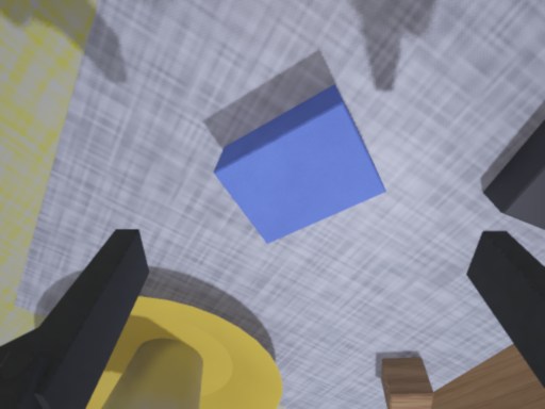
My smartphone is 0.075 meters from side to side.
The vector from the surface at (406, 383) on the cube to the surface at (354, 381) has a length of 0.049 meters.
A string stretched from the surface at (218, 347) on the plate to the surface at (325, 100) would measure 0.198 meters.
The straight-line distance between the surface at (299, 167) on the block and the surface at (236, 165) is 0.027 meters.
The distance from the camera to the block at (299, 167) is 0.146 meters.
